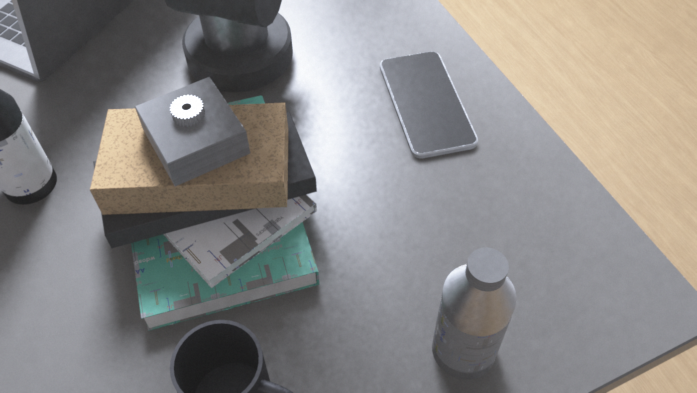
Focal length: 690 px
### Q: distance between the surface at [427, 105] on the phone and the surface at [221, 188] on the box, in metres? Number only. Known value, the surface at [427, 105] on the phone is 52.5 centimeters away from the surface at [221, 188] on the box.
0.525

